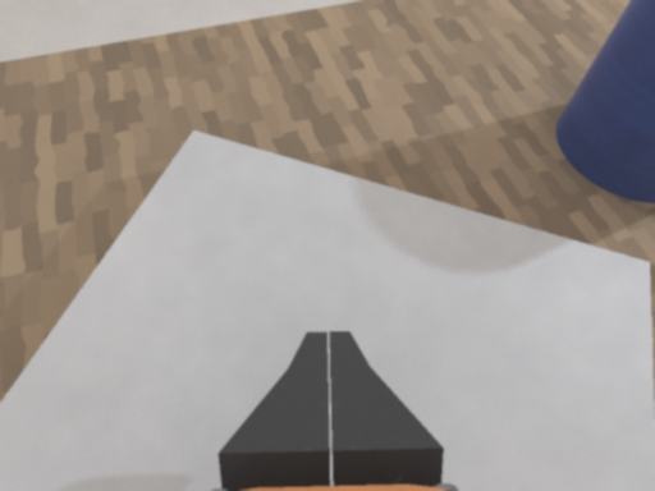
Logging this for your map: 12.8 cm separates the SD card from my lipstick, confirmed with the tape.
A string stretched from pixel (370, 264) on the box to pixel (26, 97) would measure 24.3 cm.
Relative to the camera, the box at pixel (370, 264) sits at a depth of 20.2 cm.
